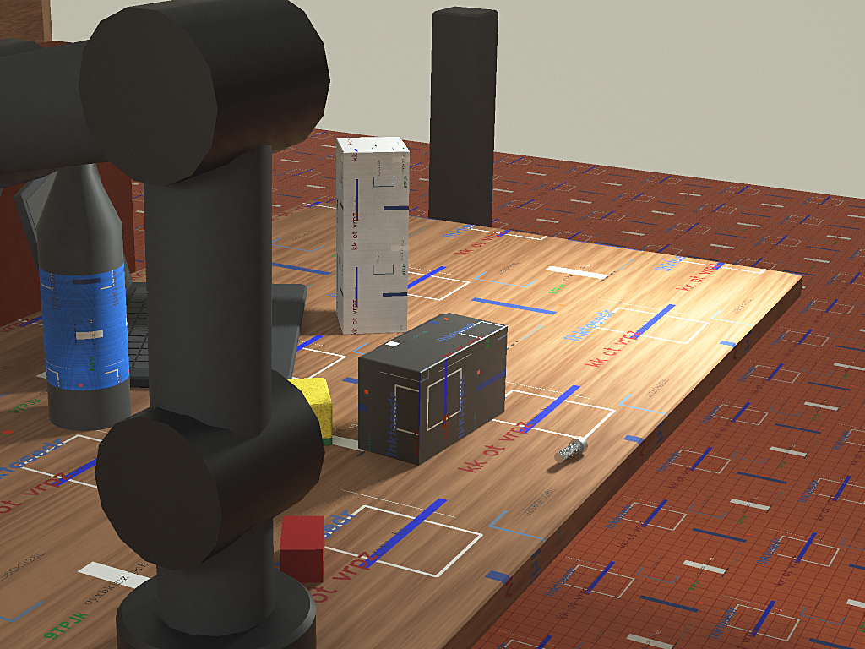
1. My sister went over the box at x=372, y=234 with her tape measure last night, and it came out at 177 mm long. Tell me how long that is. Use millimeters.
177 mm
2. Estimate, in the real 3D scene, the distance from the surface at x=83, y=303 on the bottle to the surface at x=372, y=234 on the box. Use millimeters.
approximately 313 mm
